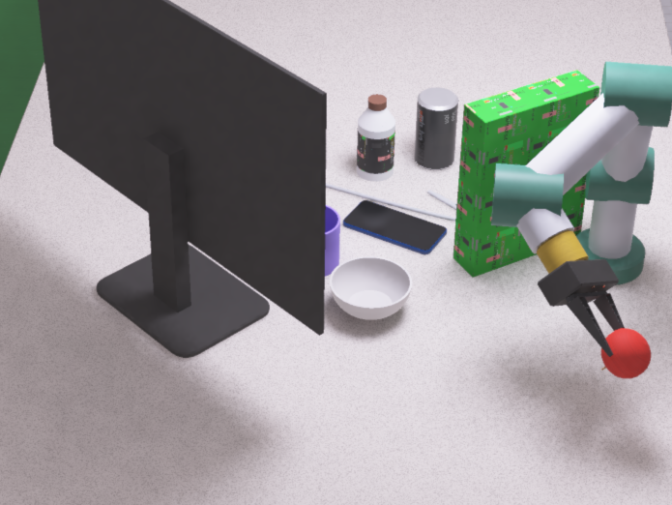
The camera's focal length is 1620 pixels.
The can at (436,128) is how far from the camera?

The camera is 8.4 feet from the can at (436,128).

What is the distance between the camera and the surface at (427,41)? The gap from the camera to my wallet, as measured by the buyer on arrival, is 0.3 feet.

It's roughly 9.7 feet from the lens.

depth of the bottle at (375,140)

Close to 8.4 feet.

